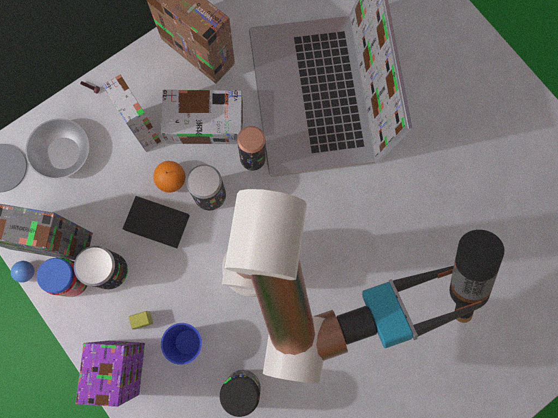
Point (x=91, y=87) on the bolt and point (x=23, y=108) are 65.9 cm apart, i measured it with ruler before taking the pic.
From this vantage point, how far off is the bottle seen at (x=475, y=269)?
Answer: 90.5 cm
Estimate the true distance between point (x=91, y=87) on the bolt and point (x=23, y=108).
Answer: 65.9 cm
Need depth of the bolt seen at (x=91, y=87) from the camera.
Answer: 142.8 cm
